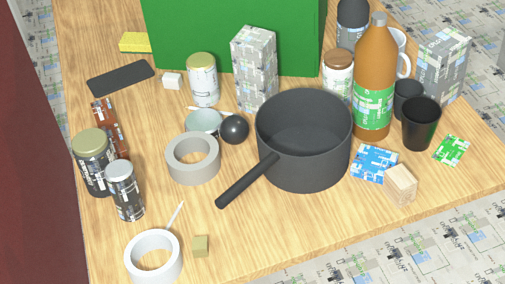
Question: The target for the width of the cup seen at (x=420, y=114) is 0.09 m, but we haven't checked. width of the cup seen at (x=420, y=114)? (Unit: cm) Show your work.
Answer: Depth ≈ 124.7 cm
Edges: (401, 124), (437, 124)
Size in the image = 437 − 401 = 36 px
Focal length ≈ 600 px
True size = depth × size in the image ÷ focal length = 124.7 × 36 ÷ 600 = 7.5 cm
